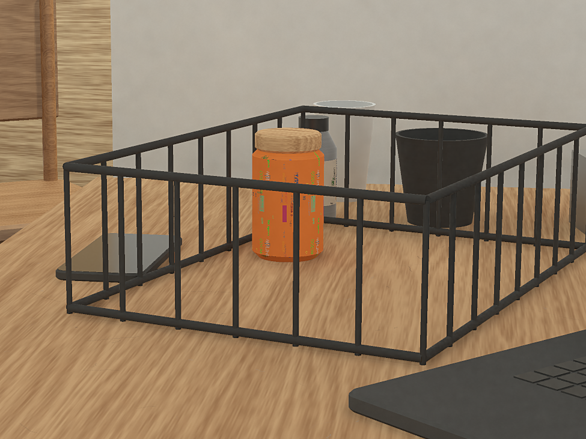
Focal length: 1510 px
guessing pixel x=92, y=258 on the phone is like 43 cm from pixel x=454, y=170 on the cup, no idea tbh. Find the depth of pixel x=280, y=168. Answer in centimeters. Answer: Pixel x=280, y=168 sits about 128.4 cm away.
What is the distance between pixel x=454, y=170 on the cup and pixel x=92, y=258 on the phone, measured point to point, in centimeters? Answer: 36.8 cm
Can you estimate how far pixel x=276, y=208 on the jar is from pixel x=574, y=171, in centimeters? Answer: Straight line: 25.7 cm.
